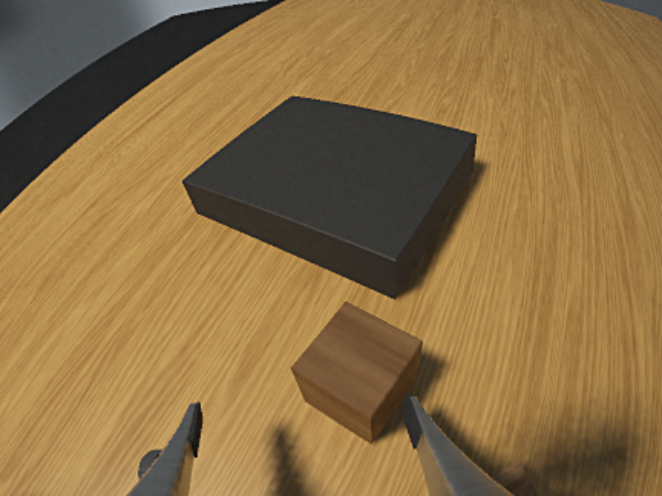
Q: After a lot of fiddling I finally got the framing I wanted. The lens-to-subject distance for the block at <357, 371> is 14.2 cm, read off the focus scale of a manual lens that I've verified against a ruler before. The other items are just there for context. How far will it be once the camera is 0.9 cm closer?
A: 13.3 cm
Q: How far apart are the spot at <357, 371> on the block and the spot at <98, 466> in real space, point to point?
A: approximately 13.9 cm
